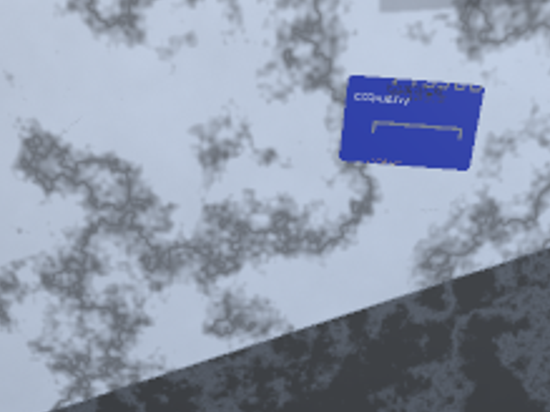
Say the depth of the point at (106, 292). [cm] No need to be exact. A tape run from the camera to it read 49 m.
Roughly 49 cm. The 49 m figure must have the wrong number or unit.
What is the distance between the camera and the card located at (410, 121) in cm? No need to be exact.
roughly 46 cm
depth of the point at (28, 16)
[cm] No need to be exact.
roughly 44 cm
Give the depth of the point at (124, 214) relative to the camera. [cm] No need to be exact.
roughly 47 cm
